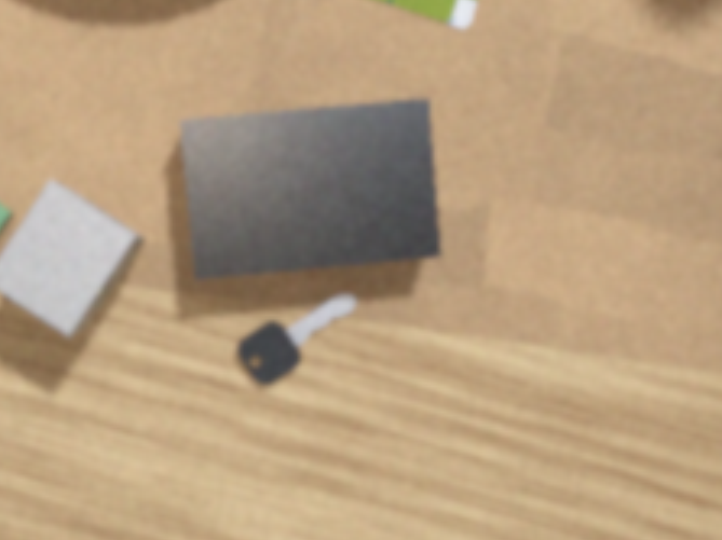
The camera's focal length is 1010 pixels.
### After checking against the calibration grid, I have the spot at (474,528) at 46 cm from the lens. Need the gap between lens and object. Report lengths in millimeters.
The camera is separated from the spot at (474,528) by 460 millimeters.

